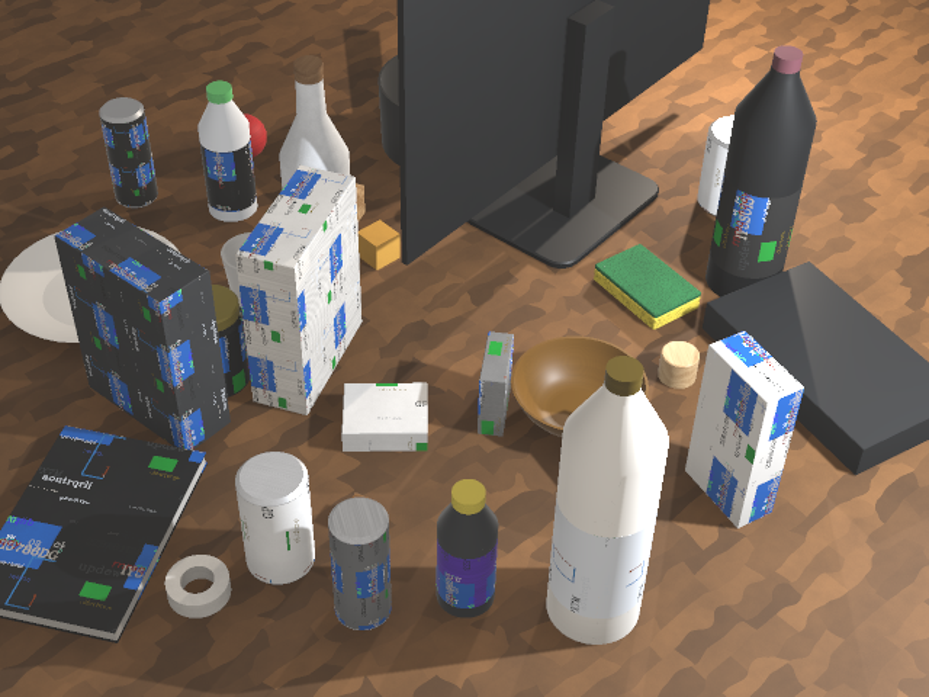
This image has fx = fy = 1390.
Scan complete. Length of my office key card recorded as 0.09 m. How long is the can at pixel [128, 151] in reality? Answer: 0.14 m
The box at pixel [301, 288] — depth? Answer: 1.38 m
